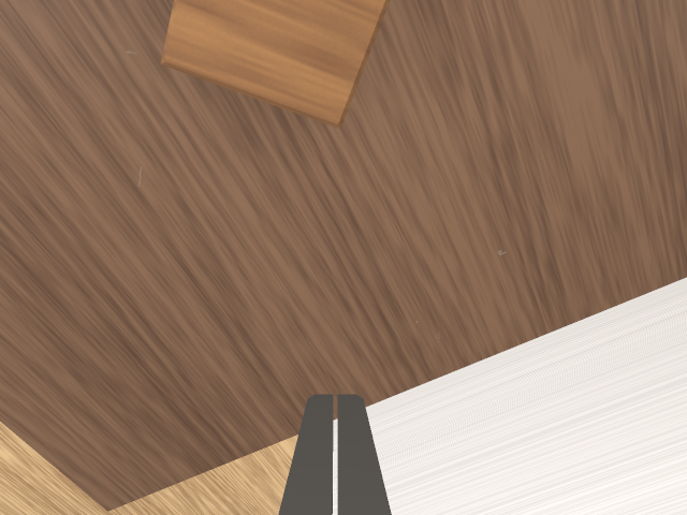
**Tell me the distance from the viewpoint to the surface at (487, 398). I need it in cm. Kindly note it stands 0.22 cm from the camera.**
I think there's been a mix-up: it looks like 65.4 cm, not 0.22 cm.

